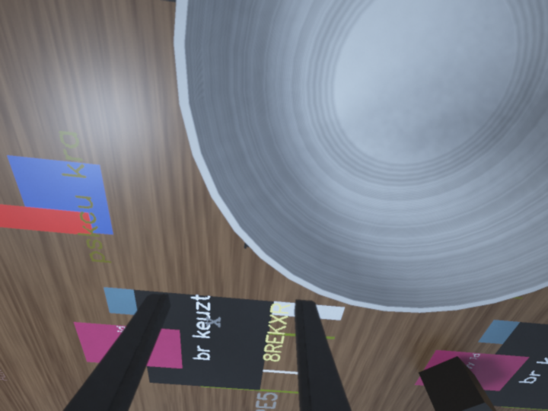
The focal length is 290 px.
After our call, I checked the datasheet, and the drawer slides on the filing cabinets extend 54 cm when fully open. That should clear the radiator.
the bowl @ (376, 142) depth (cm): 14
